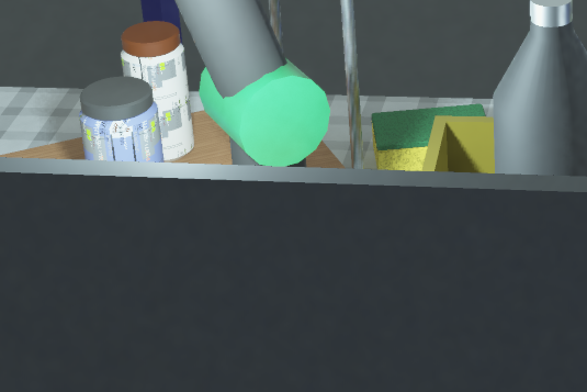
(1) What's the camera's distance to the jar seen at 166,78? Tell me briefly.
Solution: 172.6 cm, roughly.
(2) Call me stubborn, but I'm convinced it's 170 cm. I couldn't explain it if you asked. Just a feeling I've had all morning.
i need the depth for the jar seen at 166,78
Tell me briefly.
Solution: 172.6 cm or so.
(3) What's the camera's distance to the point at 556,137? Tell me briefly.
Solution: It's roughly 131.5 cm from the lens.
